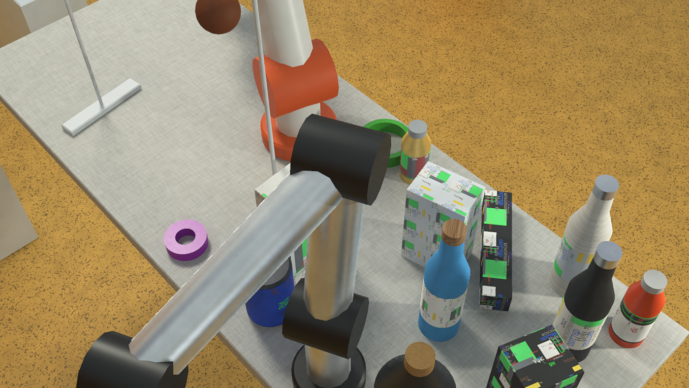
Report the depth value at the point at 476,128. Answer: 2588 millimeters.
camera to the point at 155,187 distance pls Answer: Approximately 1304 millimeters.
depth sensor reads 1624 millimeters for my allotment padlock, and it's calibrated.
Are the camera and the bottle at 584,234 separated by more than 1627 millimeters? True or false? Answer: False
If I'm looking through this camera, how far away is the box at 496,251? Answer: 1169 millimeters, roughly.
